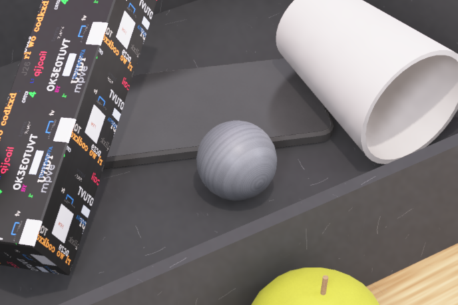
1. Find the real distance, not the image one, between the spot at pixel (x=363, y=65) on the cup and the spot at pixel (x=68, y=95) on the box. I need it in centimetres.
16.4 centimetres.
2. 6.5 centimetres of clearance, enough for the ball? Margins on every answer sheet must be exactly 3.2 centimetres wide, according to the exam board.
Yes.
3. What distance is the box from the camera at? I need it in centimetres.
66.3 centimetres.
